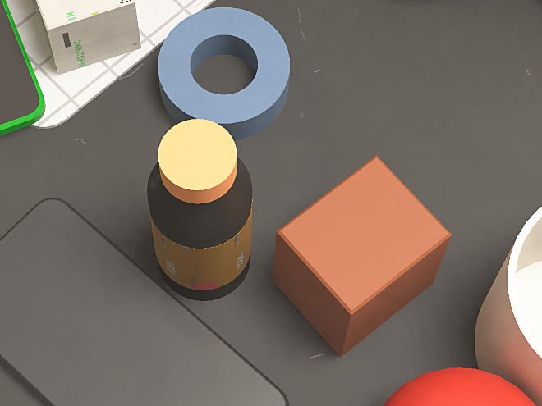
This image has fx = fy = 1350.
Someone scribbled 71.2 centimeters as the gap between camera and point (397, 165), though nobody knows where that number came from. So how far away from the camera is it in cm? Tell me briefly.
Roughly 63.5 centimeters.
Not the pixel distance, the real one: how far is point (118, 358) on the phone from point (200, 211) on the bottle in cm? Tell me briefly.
Looks like 9.7 centimeters.
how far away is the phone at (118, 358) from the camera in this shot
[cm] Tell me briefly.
Around 58.6 centimeters.
